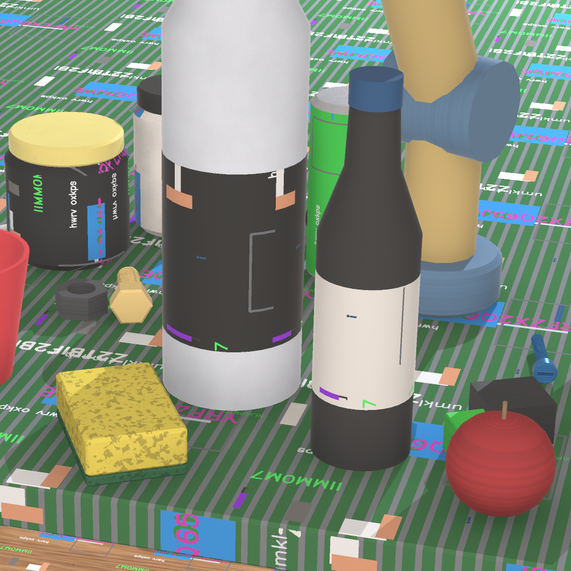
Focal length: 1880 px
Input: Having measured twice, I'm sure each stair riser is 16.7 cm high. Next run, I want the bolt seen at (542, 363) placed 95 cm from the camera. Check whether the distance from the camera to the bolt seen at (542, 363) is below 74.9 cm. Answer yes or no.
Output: no
